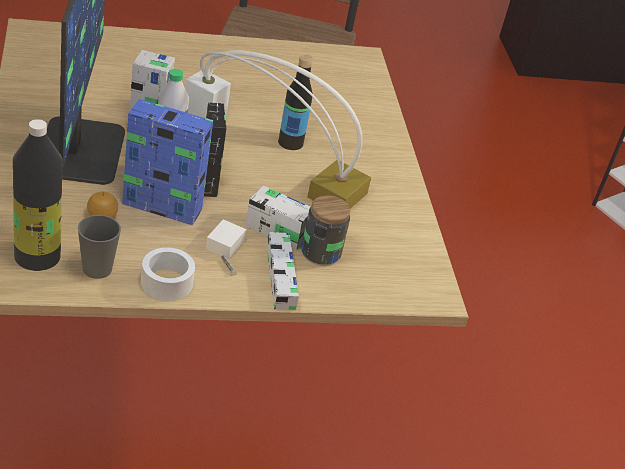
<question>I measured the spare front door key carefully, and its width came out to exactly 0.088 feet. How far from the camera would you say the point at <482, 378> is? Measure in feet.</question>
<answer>10.7 feet</answer>
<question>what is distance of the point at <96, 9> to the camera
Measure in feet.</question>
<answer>7.6 feet</answer>
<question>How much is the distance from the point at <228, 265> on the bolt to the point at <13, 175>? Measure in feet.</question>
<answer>1.5 feet</answer>
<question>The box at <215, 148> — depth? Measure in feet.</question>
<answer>7.5 feet</answer>
